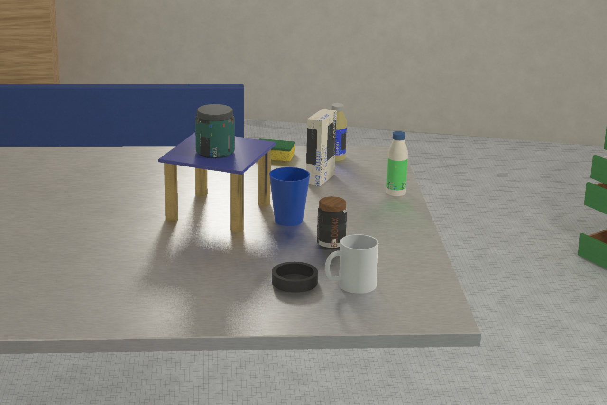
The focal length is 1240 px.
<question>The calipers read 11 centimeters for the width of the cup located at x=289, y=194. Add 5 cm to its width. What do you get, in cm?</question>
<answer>That comes to 16 cm.</answer>
